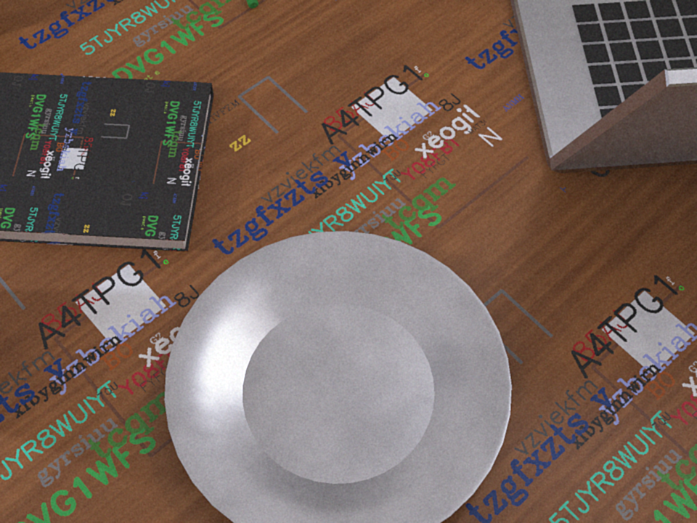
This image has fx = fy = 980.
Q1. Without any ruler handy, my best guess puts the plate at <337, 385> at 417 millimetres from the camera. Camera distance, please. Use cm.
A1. 57.3 centimeters

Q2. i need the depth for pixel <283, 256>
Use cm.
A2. 60 centimeters

